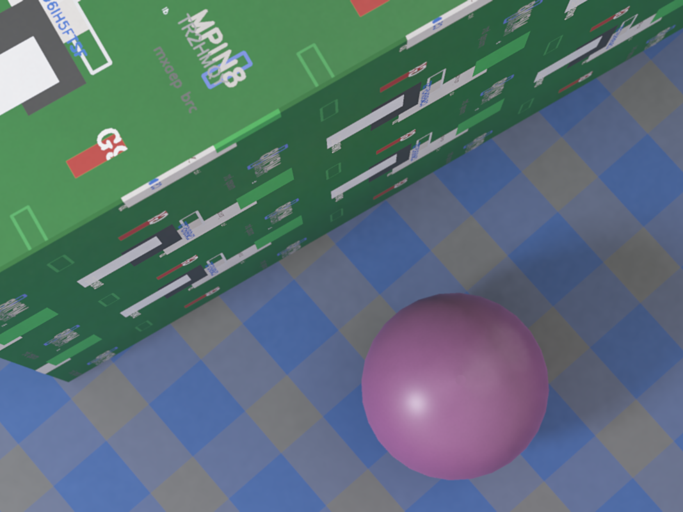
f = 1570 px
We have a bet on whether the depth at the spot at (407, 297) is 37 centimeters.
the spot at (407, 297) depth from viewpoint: 51 centimeters
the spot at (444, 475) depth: 46.6 centimeters
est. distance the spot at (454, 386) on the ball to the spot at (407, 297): 6.6 centimeters
